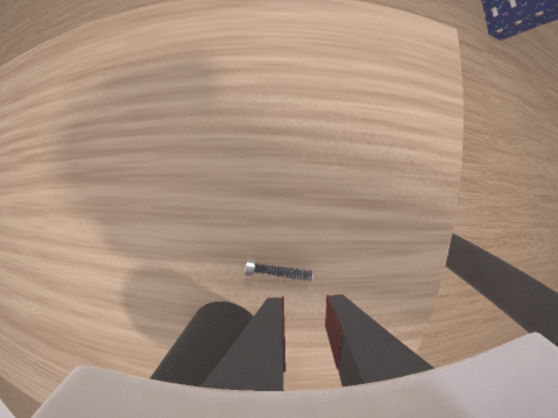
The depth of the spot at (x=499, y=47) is 71.6 centimetres.
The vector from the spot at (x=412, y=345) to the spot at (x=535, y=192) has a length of 139.3 centimetres.
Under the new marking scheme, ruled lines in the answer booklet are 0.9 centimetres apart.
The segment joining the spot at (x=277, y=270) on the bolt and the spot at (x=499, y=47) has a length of 140.8 centimetres.
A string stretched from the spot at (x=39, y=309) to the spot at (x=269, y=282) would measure 27.4 centimetres.
